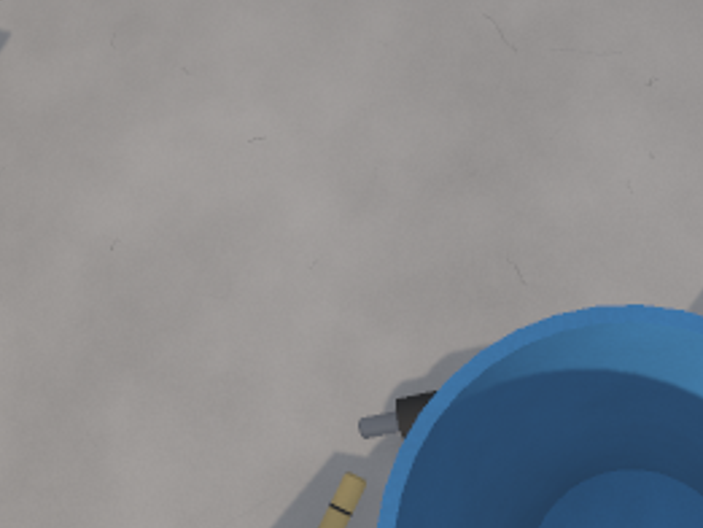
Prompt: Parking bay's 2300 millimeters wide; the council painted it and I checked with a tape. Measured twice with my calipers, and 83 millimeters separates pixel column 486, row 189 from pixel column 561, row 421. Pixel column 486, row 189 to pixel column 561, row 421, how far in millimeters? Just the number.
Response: 83

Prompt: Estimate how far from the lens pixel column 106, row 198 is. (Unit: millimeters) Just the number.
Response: 297

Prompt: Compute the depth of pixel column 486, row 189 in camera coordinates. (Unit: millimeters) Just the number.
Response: 273

